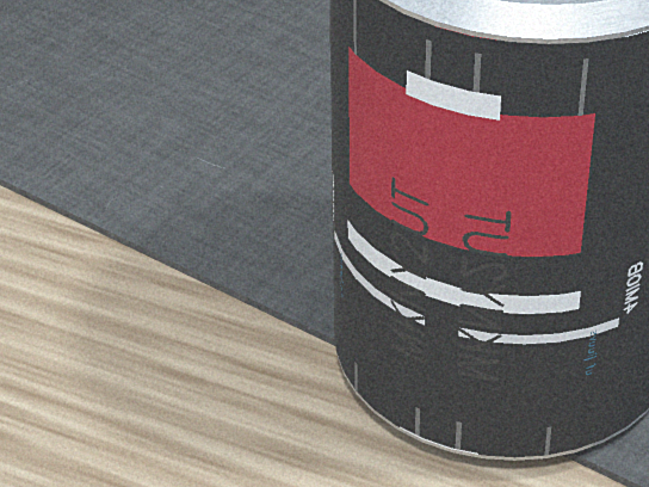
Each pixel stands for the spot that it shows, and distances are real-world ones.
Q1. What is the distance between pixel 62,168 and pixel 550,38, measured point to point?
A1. 7.1 inches

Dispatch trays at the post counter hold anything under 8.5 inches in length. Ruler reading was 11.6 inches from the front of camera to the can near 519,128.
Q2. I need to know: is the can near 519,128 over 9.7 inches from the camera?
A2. yes

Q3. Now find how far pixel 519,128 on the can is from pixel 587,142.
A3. 0.5 inches

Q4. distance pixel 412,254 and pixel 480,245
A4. 0.6 inches

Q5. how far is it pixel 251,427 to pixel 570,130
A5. 4.2 inches

